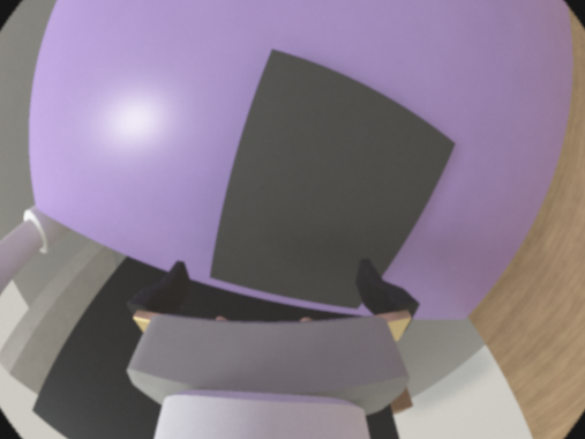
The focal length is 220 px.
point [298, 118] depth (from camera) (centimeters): 15.1
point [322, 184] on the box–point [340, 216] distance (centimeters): 3.5
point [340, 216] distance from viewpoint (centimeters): 19
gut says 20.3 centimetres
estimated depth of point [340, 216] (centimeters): 19
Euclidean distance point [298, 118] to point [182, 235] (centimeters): 17.5
